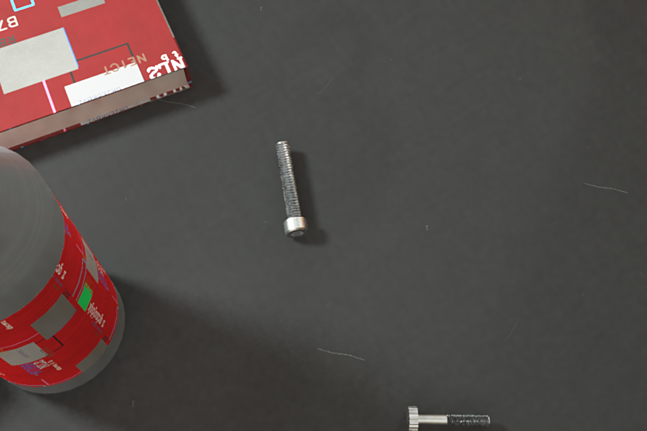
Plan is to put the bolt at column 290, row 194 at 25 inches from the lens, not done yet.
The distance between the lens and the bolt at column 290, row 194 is 16 inches.
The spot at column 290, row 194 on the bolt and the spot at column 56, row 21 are 7 inches apart.
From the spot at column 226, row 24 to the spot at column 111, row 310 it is 8 inches.
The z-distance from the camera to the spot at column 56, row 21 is 18 inches.
